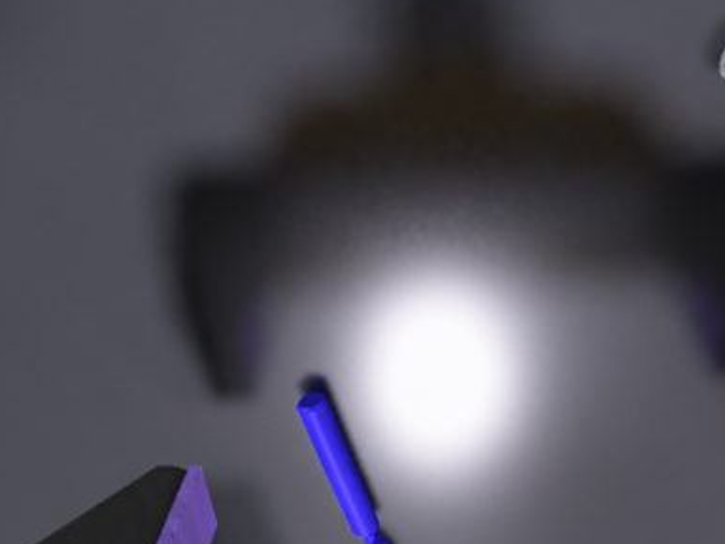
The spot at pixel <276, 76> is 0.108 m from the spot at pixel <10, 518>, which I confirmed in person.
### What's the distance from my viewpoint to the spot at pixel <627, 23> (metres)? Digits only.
0.096

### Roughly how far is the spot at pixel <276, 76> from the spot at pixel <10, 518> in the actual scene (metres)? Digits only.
0.108

